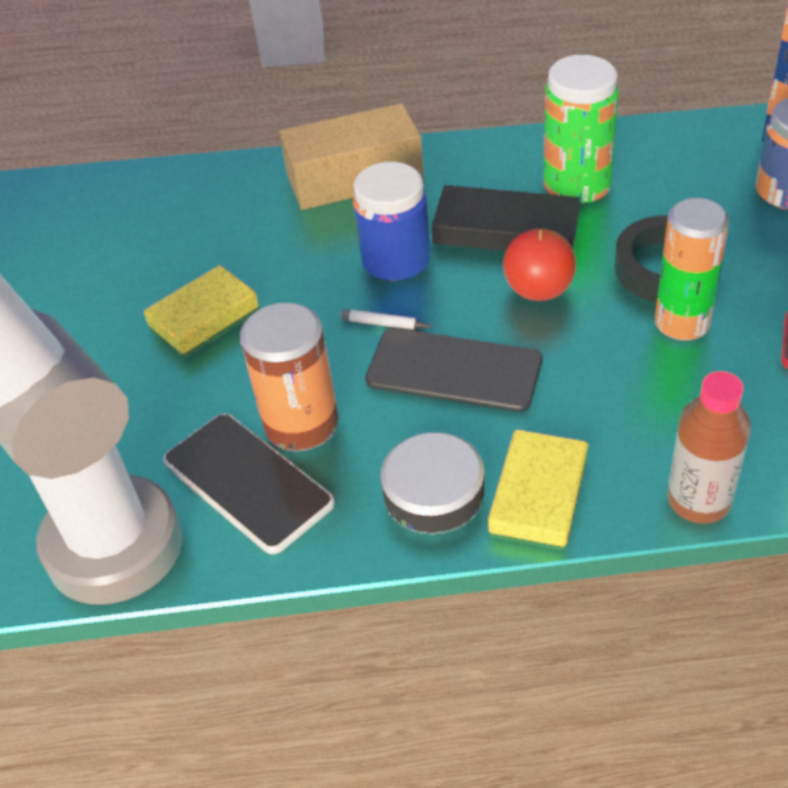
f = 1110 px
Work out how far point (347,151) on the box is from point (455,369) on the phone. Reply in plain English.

Looks like 29.4 centimetres.

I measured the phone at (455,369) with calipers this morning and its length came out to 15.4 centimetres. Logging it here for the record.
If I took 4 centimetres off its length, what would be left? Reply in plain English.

That comes to 11.4 centimetres.

